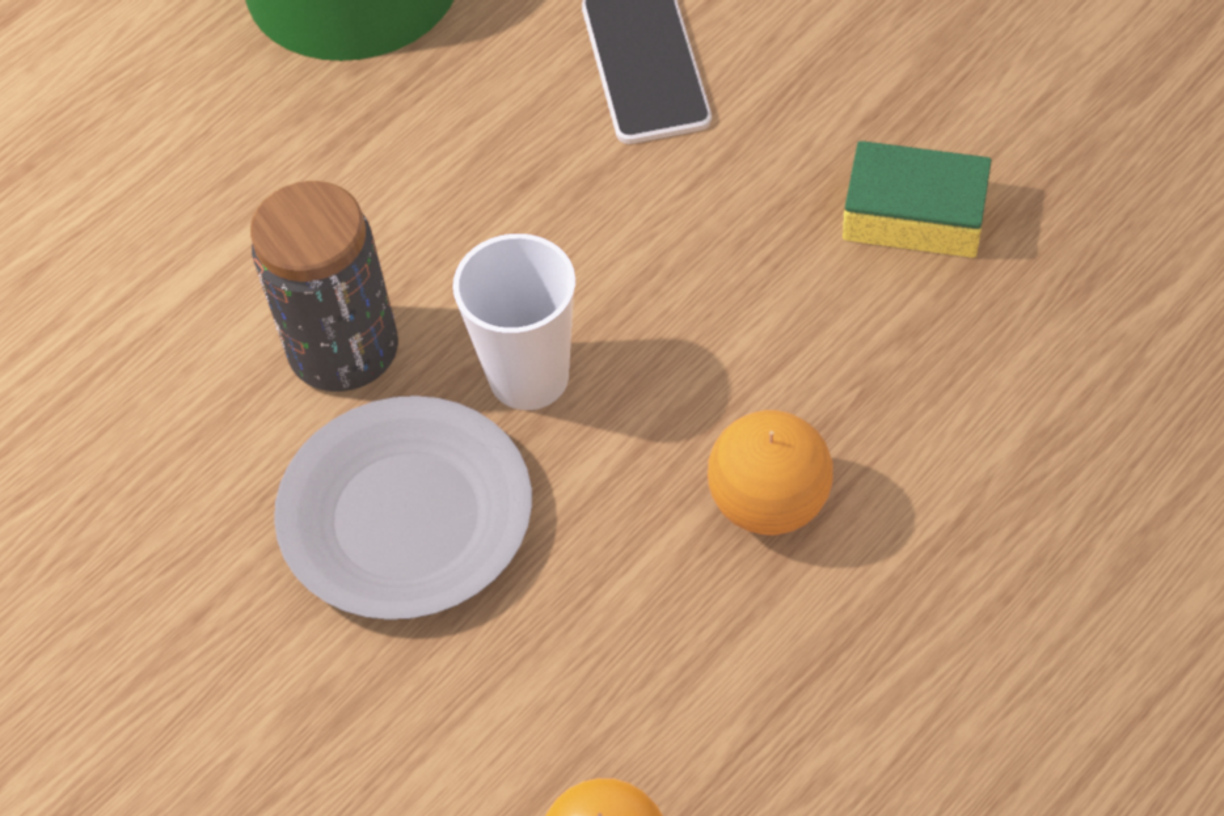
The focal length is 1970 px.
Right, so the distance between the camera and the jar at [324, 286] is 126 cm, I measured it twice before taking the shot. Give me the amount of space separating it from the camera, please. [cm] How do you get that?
Depth ≈ 126.0 cm, as given
So the depth is 126.0 cm.
